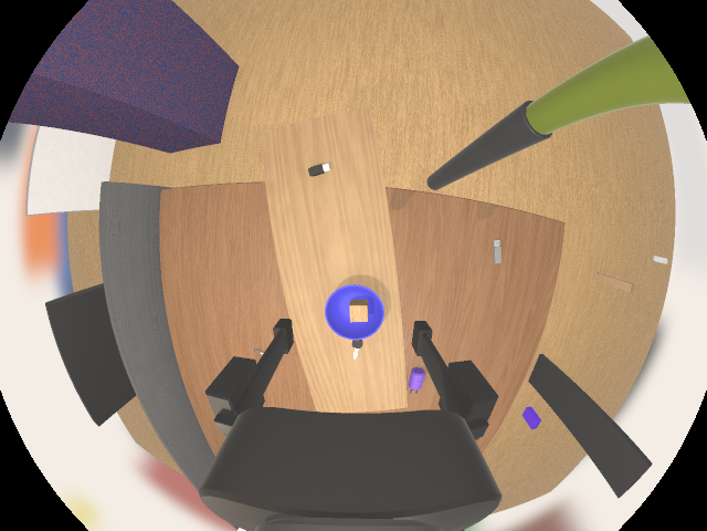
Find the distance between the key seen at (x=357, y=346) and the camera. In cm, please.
Depth: 43.1 cm.
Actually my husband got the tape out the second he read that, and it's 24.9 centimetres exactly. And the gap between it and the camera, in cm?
The camera is 24.9 cm from the key seen at (x=357, y=346).
